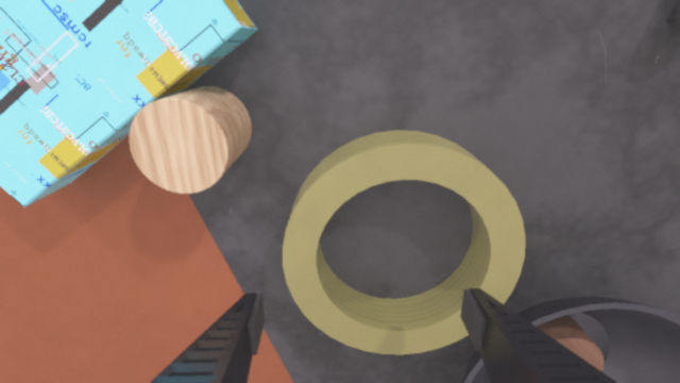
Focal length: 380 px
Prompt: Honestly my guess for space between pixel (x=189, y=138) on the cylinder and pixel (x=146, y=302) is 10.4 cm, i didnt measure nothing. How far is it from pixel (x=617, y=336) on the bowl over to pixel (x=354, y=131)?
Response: about 17.9 cm

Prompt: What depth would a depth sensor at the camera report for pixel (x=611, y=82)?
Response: about 16.1 cm

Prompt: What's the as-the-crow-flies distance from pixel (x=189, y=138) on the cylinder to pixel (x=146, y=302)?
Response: about 11.9 cm

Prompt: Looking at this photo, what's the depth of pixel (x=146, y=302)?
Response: about 20.4 cm

